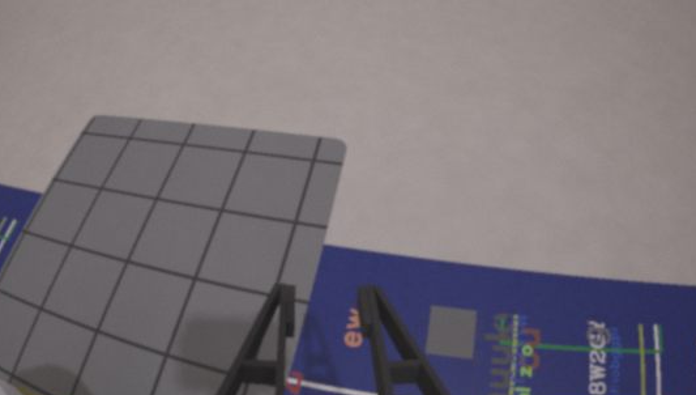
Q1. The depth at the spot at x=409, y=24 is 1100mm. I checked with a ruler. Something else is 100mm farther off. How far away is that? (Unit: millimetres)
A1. 1200mm

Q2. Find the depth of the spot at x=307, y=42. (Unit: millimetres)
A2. about 1066mm

